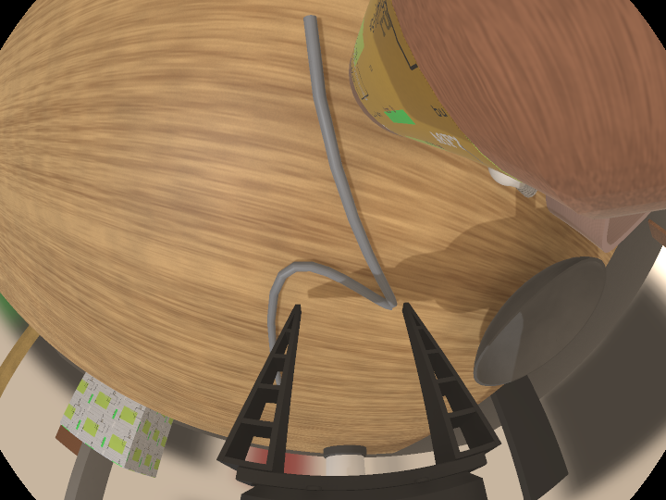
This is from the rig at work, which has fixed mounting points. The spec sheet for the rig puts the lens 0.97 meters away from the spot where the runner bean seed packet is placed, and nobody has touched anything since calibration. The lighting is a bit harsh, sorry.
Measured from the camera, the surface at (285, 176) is 0.115 meters away.
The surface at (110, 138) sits 0.095 meters from the camera.
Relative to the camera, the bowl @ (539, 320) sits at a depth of 0.177 meters.
